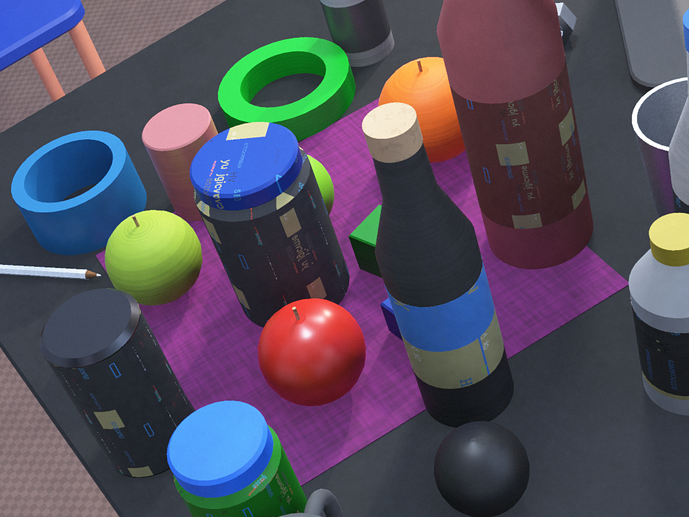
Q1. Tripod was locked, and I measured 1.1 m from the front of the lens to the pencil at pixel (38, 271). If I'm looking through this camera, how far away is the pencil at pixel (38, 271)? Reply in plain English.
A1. The depth is 1.1 m.

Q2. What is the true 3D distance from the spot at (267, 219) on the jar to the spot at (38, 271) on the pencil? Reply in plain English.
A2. I get 0.282 m.

